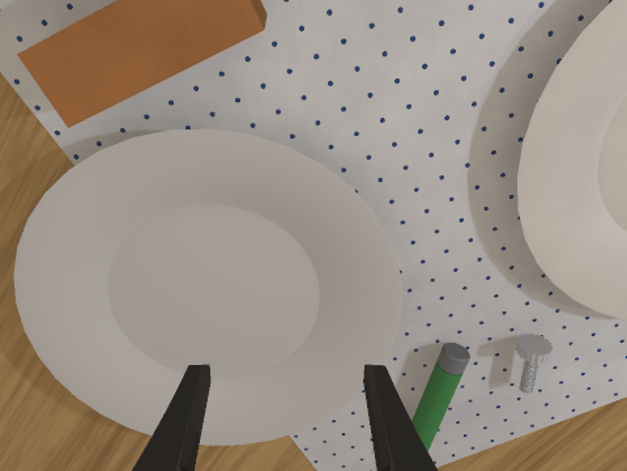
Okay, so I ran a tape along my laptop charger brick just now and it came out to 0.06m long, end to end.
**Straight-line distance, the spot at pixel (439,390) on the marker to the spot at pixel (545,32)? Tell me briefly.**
About 0.201m, straight-line.

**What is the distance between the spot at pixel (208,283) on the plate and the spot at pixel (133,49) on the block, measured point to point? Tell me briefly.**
Roughly 0.134m in a straight line.

